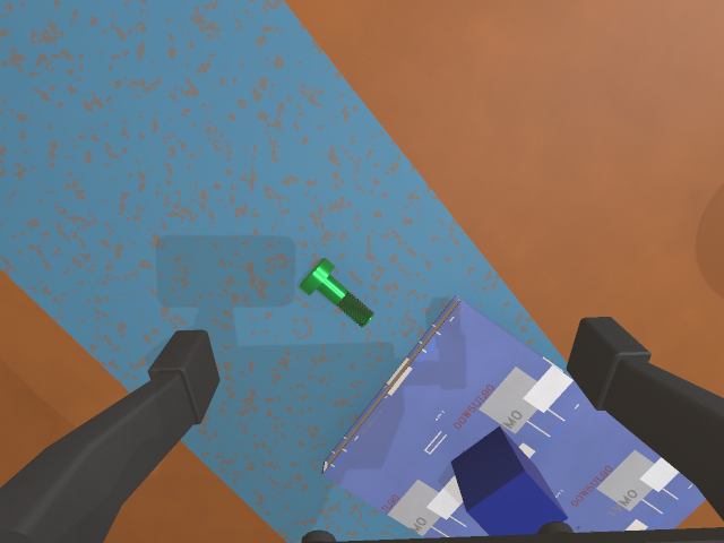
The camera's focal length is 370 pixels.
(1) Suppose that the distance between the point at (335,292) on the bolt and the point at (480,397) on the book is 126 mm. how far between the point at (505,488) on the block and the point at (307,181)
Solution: It comes to 226 mm.
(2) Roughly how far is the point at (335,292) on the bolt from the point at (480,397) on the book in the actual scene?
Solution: Straight line: 126 mm.
